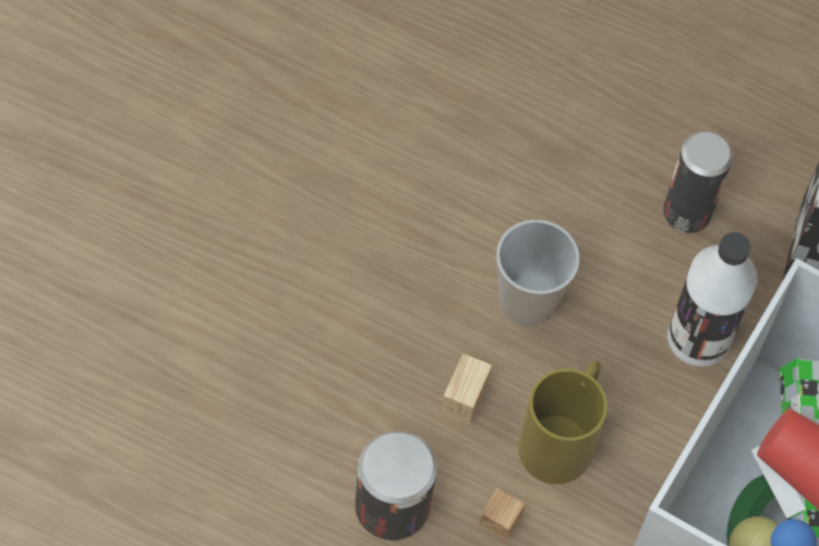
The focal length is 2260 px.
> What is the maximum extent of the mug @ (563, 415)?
around 12 centimeters
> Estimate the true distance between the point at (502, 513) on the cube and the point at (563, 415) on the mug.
About 14 centimeters.
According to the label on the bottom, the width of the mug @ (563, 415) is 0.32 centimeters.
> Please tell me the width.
Roughly 8 centimeters. The 0.32 centimeters figure must have the wrong number or unit.
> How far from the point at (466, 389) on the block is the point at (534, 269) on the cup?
About 17 centimeters apart.
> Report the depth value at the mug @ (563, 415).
228 centimeters or so.
